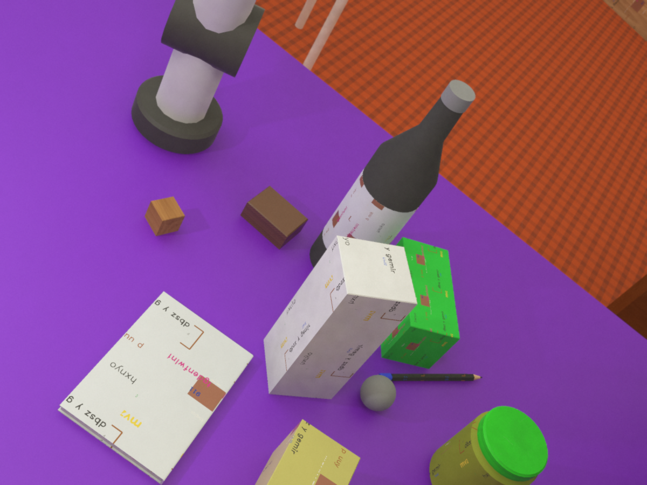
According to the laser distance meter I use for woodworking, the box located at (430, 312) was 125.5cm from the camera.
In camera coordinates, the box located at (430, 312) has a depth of 125.5cm.
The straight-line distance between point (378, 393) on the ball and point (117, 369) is 37.1cm.
